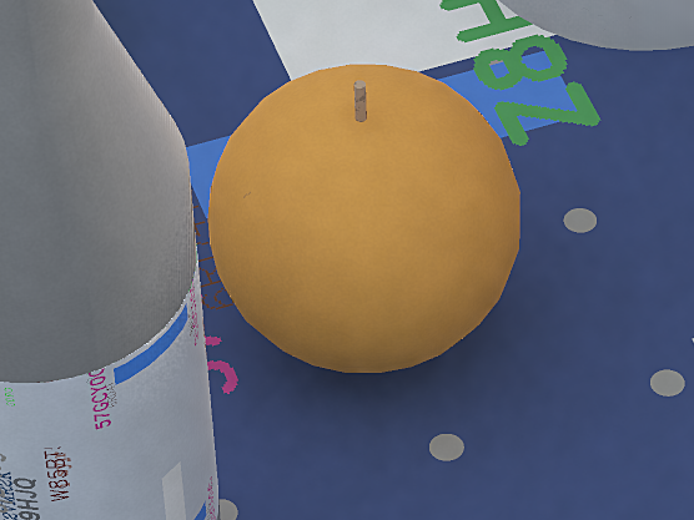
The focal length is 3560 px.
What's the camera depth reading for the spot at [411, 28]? The camera is separated from the spot at [411, 28] by 86.9 cm.
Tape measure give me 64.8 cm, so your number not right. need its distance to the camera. The camera is separated from the spot at [411, 28] by 64.8 cm.
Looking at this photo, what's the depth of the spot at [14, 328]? The camera is separated from the spot at [14, 328] by 47.4 cm.
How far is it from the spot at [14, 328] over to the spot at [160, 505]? Measured in 3D, the distance from the spot at [14, 328] to the spot at [160, 505] is 5 cm.
